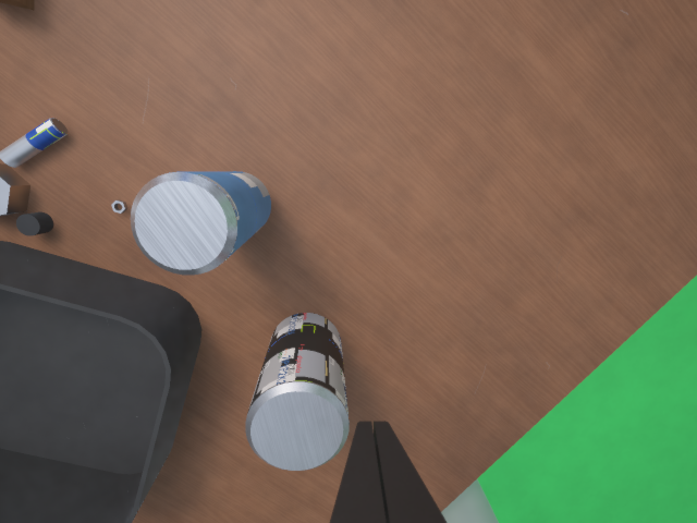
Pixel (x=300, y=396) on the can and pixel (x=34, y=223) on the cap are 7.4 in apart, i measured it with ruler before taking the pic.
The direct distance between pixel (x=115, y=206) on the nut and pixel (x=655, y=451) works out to 55.2 in.
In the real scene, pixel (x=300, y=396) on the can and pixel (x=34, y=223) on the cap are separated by 7.4 in, point to point.
